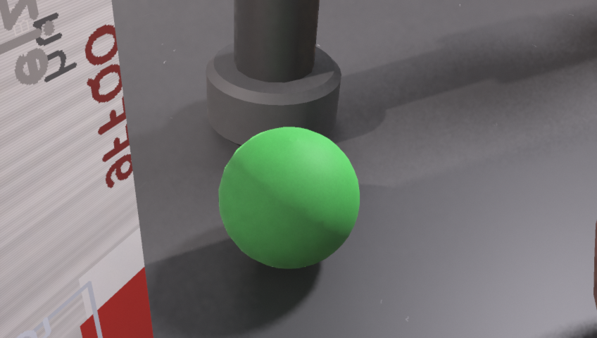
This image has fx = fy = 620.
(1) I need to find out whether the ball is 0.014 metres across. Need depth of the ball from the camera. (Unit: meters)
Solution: 0.223
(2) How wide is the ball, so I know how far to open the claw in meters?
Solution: 0.054
